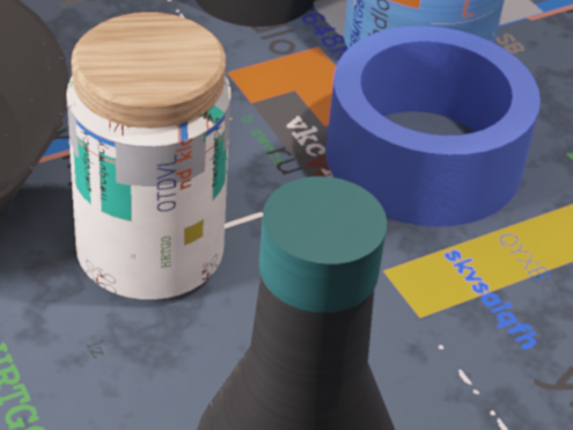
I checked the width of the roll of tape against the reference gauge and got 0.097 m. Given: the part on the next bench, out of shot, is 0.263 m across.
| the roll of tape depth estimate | 0.677 m |
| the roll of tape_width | 0.097 m |
